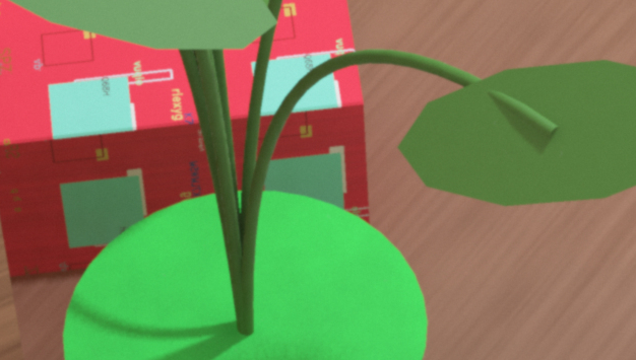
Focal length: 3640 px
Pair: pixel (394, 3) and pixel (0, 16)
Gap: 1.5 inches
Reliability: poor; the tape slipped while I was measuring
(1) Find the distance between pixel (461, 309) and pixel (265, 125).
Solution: Estimated: 3.9 inches.
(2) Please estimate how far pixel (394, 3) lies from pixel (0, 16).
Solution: Roughly 6.8 inches.
